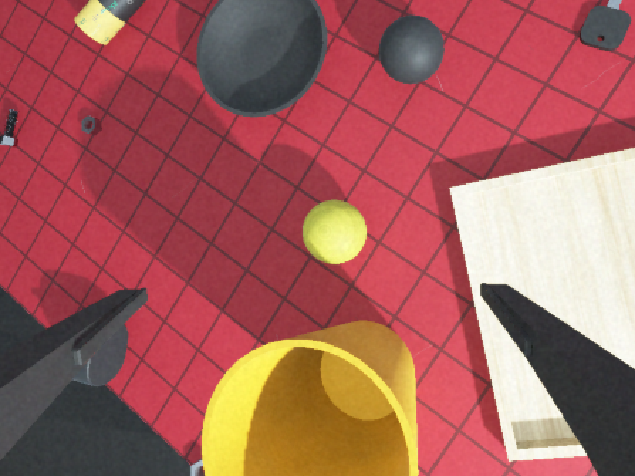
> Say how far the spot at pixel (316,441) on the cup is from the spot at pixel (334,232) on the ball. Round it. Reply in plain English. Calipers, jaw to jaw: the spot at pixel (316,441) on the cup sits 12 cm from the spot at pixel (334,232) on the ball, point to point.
Based on your figure, 12 cm.
